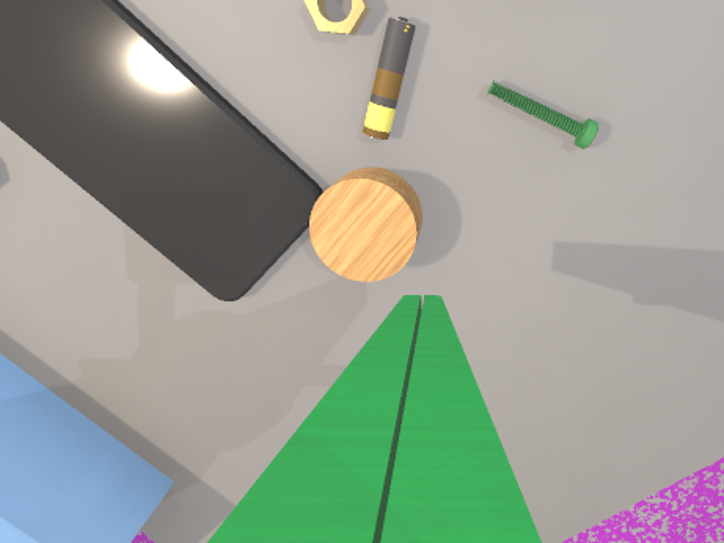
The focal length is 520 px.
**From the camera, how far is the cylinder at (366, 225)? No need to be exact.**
0.2 meters

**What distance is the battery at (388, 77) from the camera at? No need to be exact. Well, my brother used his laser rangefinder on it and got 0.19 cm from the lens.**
I think there's been a mix-up: it looks like 0.19 meters, not 0.19 cm.

